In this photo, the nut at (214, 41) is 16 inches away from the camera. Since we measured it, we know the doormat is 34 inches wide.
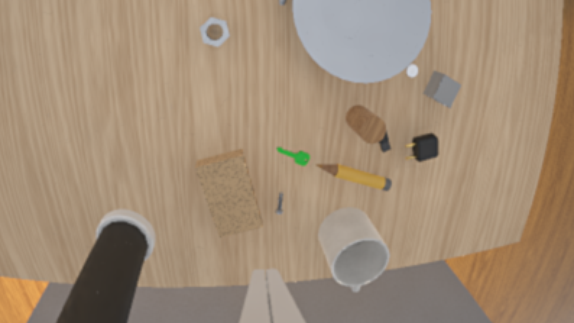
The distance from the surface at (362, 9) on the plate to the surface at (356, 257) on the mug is 14 inches.
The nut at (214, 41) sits 16 inches from the camera.
